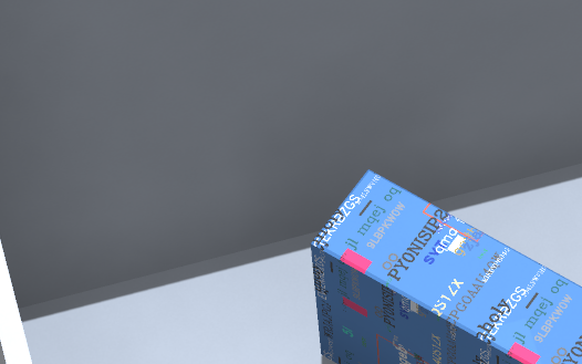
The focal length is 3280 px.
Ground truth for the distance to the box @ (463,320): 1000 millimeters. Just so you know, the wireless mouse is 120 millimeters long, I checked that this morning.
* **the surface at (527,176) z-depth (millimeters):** 1111
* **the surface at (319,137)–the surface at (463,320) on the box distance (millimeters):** 91
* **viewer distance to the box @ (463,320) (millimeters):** 1000
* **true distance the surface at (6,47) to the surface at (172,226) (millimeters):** 128
